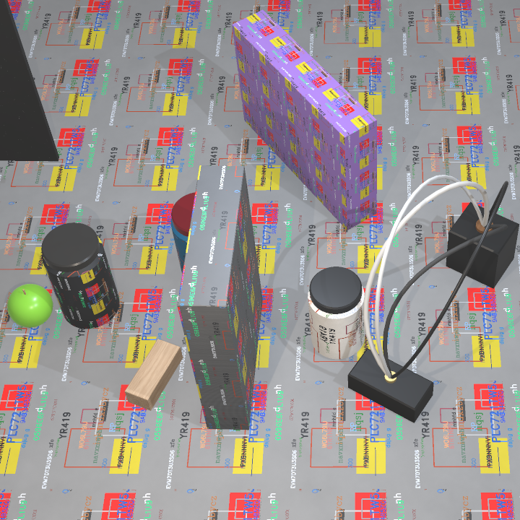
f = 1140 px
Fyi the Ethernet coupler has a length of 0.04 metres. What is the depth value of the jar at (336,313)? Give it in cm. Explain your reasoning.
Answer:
Physical size ≈ 7.1 cm
Edges: (309, 312), (362, 312)
Apparent size = 362 − 309 = 53 px
Distance = focal length × physical size ÷ apparent size = 1140 × 7.1 ÷ 53 = 152.7 cm
